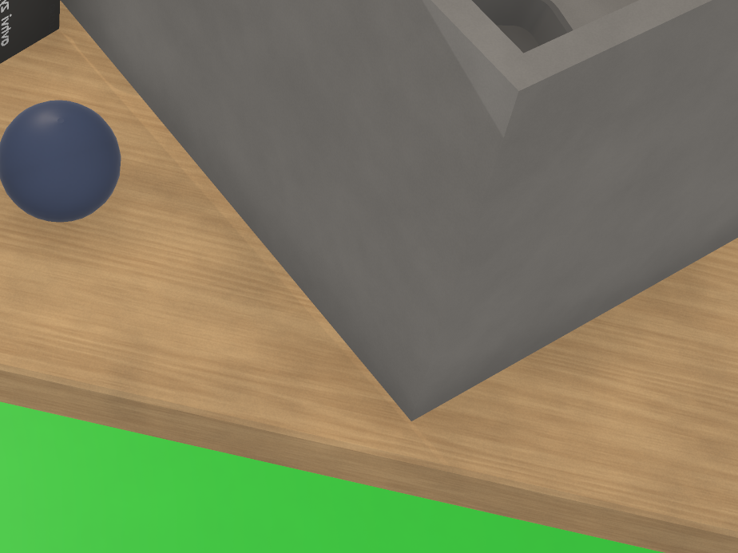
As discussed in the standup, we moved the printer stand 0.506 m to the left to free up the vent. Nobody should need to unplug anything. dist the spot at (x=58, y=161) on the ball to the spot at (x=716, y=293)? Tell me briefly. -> Around 0.326 m.
